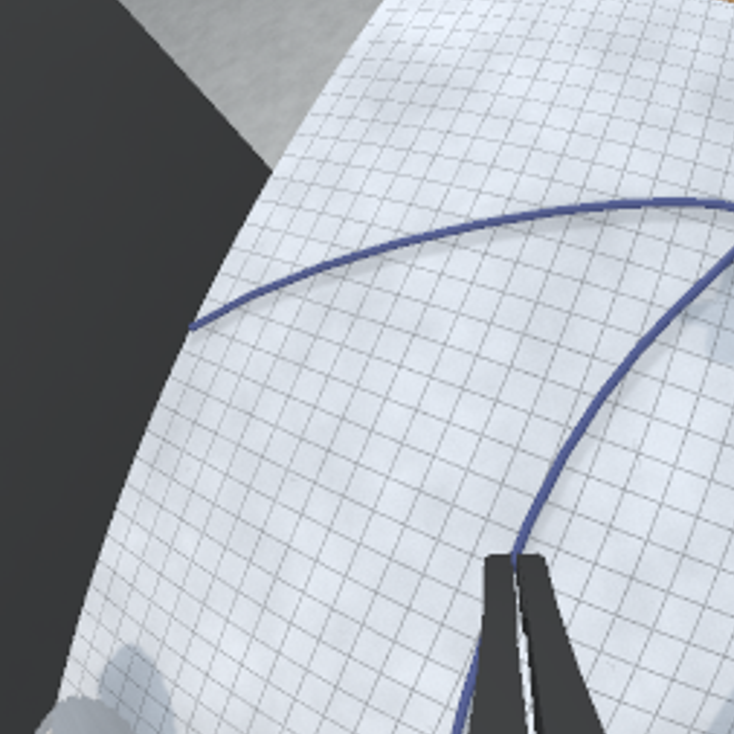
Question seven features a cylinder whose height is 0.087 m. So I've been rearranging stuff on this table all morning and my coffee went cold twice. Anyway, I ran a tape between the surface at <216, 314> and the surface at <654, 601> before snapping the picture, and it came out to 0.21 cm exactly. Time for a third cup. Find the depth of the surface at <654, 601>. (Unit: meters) 0.173 m
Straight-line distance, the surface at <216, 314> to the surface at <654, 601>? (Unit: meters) That 0.21 cm doesn't fit this picture. I'd estimate 0.215 m.
